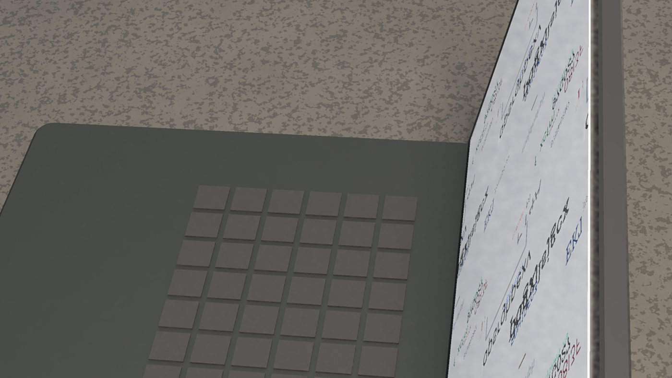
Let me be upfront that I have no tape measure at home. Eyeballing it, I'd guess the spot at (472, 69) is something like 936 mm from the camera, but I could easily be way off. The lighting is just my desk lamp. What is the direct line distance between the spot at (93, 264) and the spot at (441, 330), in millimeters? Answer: 172
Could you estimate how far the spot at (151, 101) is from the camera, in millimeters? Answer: 740
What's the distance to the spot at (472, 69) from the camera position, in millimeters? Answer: 744
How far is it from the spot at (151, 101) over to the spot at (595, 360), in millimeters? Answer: 455
